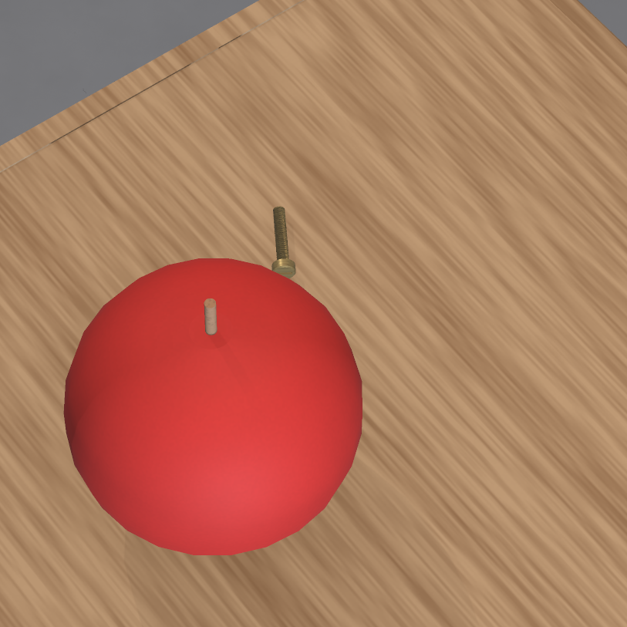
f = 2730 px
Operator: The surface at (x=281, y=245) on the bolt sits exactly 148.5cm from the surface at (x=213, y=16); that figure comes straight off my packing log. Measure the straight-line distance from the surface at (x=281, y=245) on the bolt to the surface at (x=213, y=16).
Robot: 148.5cm
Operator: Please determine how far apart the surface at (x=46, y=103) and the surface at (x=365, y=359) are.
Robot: approximately 145.7cm
